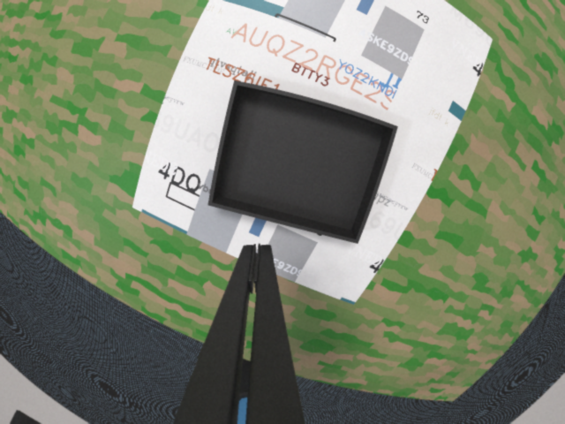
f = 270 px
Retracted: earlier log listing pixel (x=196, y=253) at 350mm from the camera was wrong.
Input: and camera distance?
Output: I'd say 263mm.
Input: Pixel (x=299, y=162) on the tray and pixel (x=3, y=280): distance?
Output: Somewhere around 2919mm.
